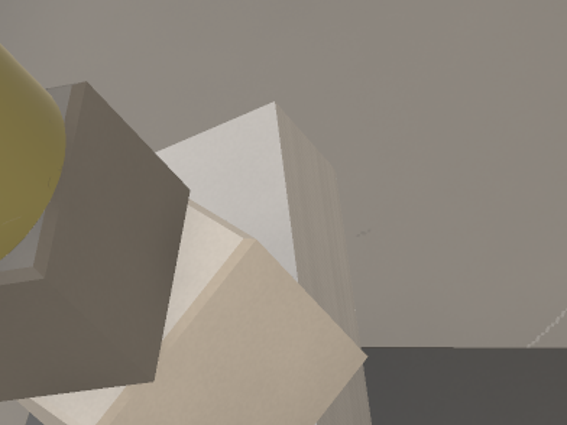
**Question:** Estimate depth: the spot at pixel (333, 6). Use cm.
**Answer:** Looks like 68.6 cm.

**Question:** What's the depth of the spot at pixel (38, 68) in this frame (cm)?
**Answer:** I'd say 72.2 cm.

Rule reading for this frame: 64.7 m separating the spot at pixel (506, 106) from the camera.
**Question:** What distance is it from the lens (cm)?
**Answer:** I think there's been a mix-up: it looks like 64.7 cm, not 64.7 m.

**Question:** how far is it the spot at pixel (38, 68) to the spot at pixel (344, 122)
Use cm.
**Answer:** About 8.9 cm.

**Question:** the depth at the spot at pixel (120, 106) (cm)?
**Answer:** That's 70.2 cm.

